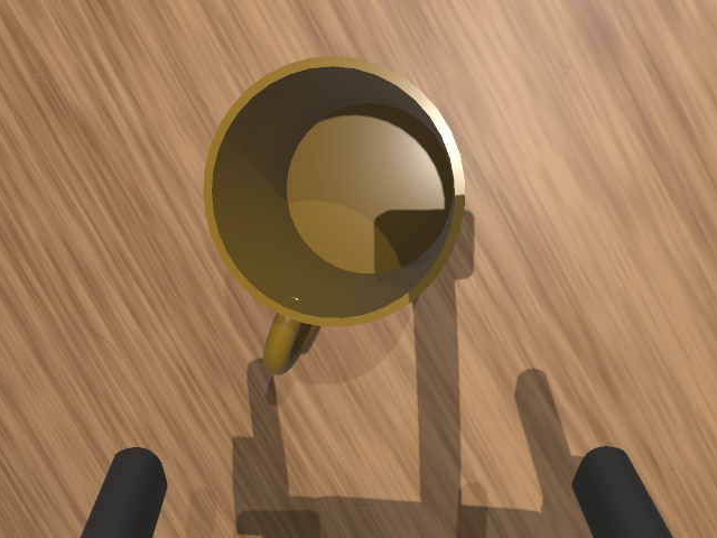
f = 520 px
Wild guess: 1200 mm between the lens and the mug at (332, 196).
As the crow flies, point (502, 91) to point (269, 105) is 108 mm.
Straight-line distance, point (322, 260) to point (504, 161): 95 mm.
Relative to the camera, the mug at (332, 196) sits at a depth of 244 mm.
